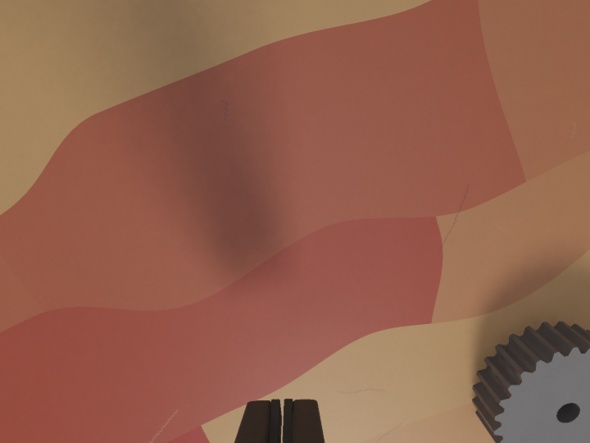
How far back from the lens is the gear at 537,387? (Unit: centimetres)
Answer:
13.3
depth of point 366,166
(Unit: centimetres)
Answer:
12.1
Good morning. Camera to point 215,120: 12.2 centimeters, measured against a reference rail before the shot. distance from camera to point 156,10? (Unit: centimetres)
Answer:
11.2
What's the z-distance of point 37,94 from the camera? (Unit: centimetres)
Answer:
11.6
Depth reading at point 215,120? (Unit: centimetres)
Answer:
12.2
